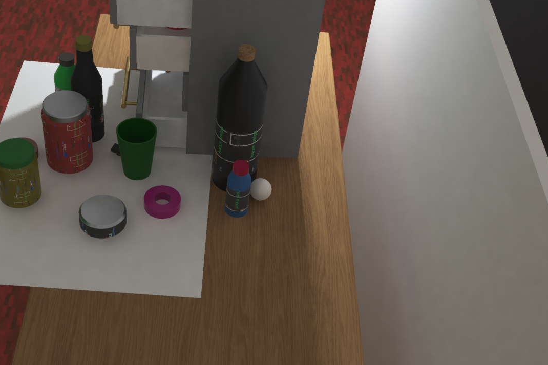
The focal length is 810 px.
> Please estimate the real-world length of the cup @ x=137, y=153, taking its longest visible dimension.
About 0.12 m
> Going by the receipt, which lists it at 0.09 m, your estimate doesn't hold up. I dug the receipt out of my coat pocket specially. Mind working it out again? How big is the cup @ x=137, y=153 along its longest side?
0.09 m
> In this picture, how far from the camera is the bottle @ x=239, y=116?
About 1.09 m
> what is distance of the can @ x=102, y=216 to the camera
About 1.1 m
